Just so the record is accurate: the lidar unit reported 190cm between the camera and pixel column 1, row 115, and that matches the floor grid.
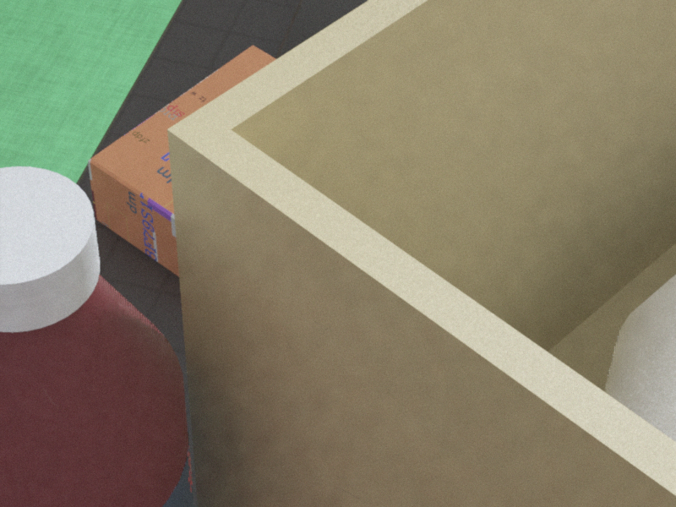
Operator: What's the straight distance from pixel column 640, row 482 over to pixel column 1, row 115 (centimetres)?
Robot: 167.9
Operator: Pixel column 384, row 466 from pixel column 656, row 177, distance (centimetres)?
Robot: 19.7
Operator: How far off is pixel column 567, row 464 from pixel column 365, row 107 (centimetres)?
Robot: 10.4
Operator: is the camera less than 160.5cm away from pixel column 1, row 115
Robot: No
